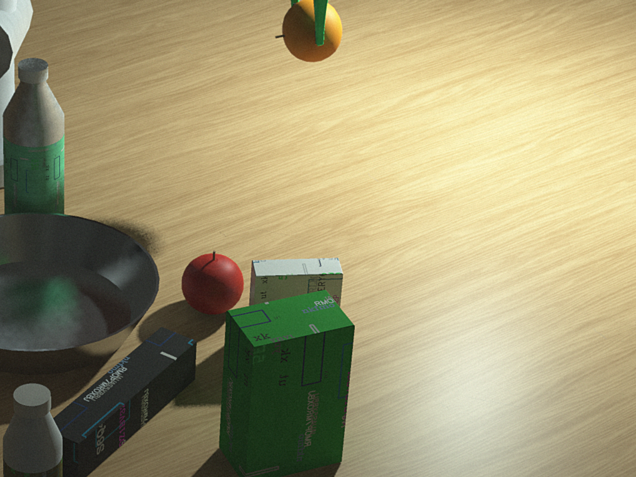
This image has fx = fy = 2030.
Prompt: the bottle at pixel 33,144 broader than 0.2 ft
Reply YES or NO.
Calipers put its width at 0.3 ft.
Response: YES

